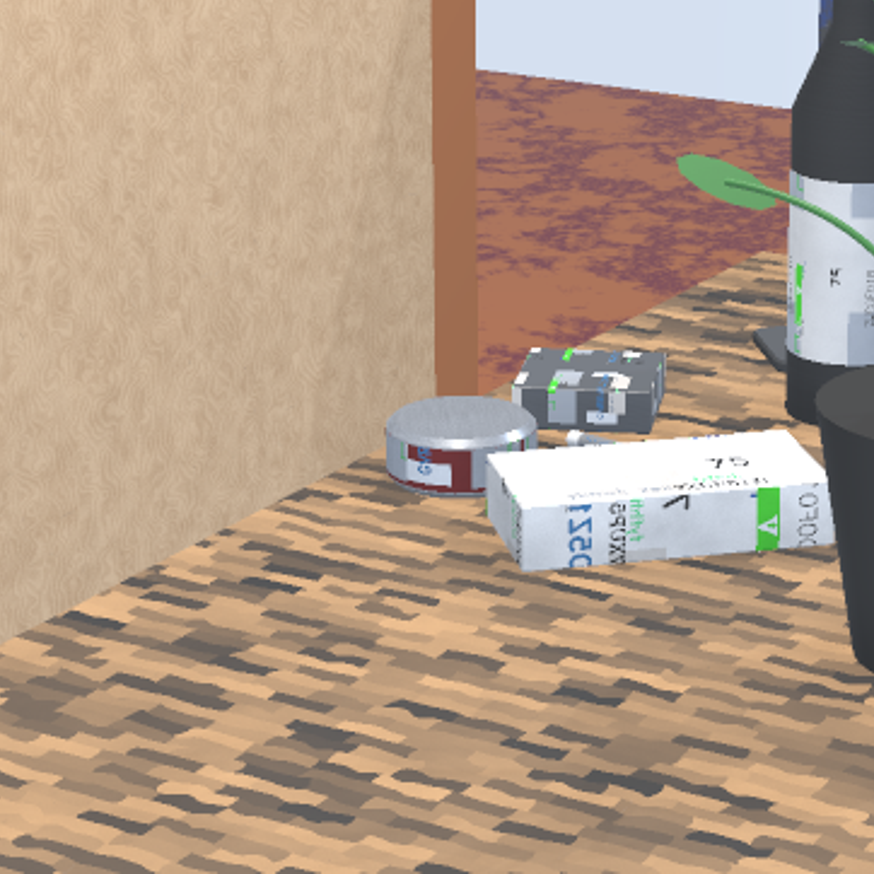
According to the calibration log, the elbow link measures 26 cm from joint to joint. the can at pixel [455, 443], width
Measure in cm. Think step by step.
Distance ≈ 174.2 cm
Edge pixels: (387, 447), (534, 447)
Apparent size = 534 − 387 = 147 px
Focal length ≈ 3130 px
True size = distance × apparent size / focal length = 174.2 × 147 / 3130 = 8.2 cm
